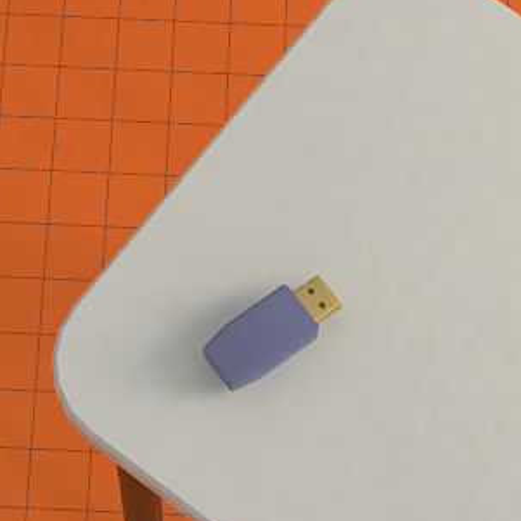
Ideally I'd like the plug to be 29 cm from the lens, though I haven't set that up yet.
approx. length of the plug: 3 cm.
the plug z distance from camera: 37 cm.
